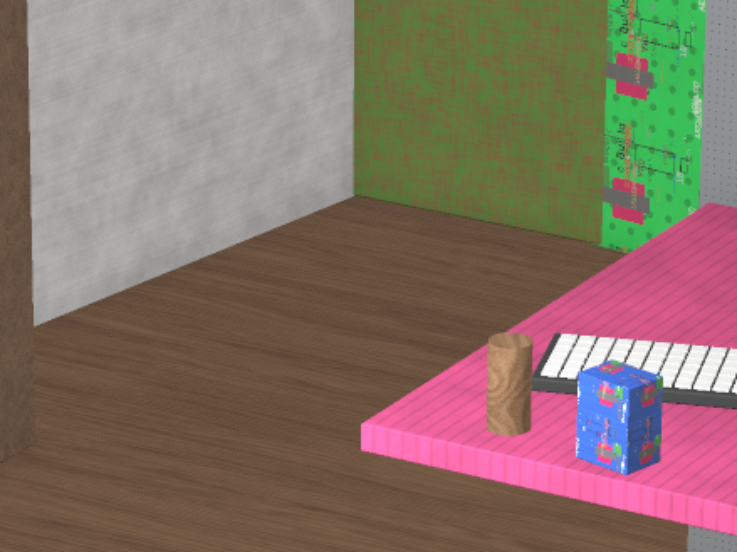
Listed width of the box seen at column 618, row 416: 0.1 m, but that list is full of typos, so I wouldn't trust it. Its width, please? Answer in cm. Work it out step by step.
Depth ≈ 457.4 cm
Endpoints: (578, 415), (661, 418)
Size in pixels = √((661 − 578)² + (418 − 415)²) = 83 px
Focal length ≈ 4840 px
Physical size = depth × size in pixels ÷ focal length = 457.4 × 83 ÷ 4840 = 7.8 cm
